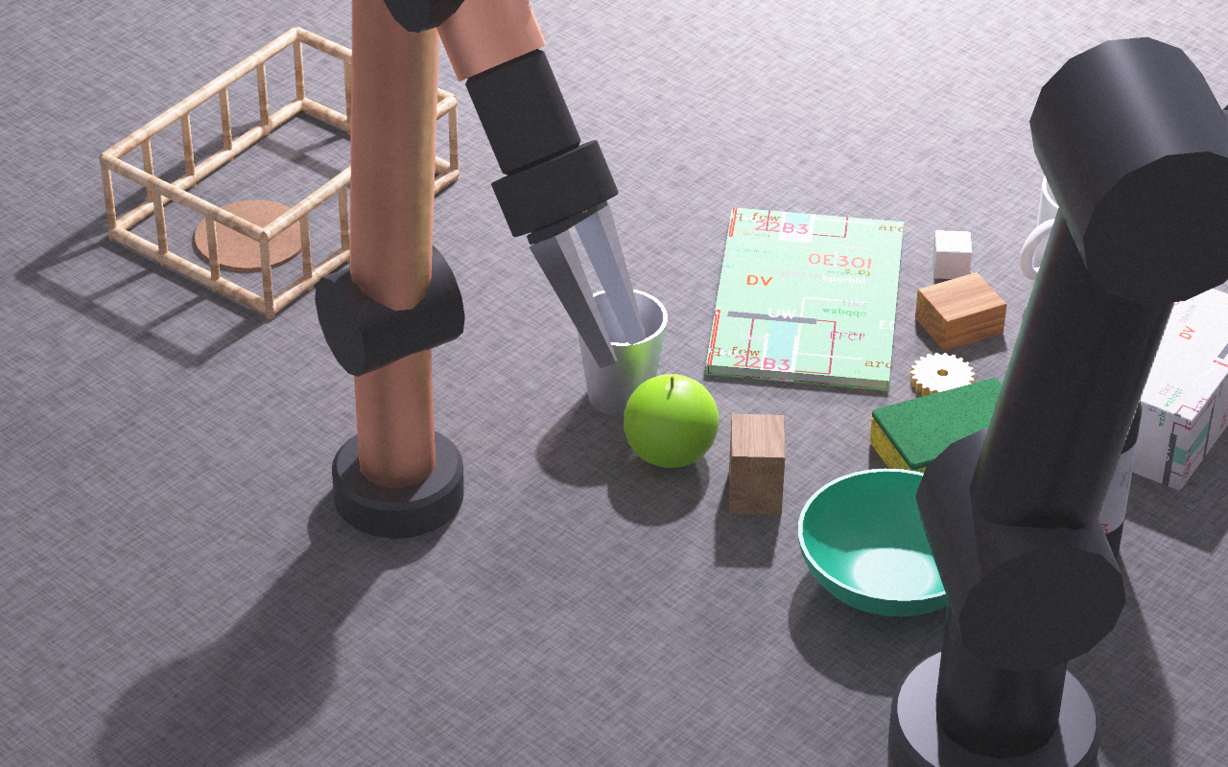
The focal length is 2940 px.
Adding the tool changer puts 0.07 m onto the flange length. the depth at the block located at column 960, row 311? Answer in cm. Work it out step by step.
Actual size ≈ 6.7 cm
Endpoints: (920, 323), (1001, 298)
Size in pixels = sqrt((1001 - 920)^2 + (323 - 298)^2) = 85 px
Depth = focal length * actual size / size in pixels = 2940 * 6.7 / 85 = 231.7 cm
